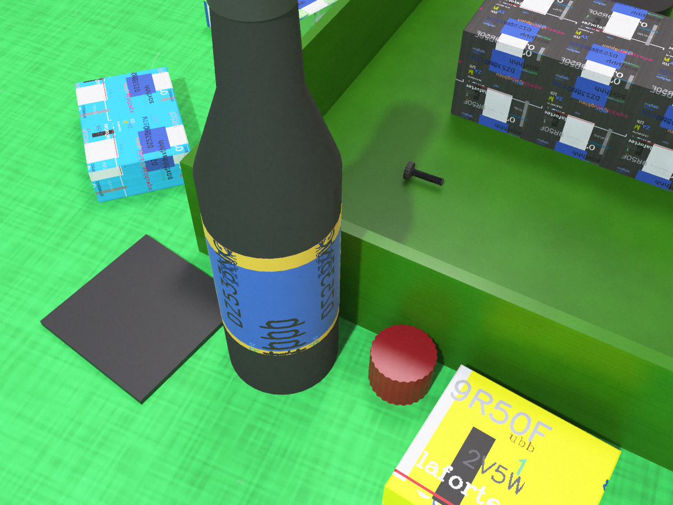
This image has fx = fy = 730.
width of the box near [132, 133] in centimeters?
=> 6.3 cm
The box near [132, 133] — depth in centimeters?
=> 46.6 cm
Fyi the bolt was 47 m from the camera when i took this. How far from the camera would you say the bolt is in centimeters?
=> I think there's been a mix-up: it looks like 47.1 cm, not 47 m.
